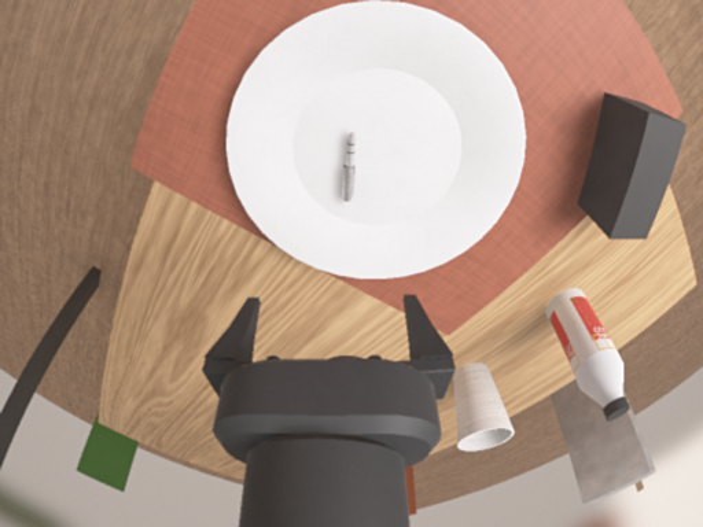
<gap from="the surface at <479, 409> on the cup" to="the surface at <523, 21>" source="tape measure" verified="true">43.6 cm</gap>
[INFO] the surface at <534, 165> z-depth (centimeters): 28.4
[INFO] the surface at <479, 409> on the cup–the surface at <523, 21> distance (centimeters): 43.6
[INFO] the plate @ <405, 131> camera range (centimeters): 26.7
